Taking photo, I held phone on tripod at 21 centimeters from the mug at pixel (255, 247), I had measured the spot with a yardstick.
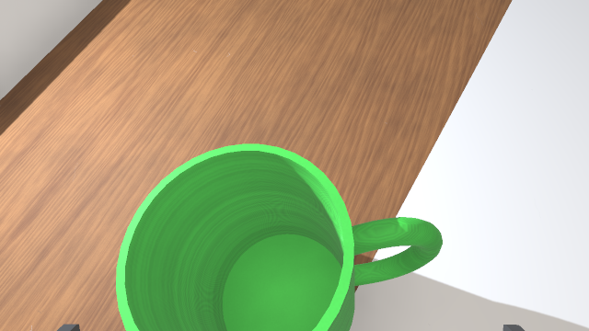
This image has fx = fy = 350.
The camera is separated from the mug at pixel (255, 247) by 21 centimeters.
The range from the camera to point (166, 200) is 13 centimeters.
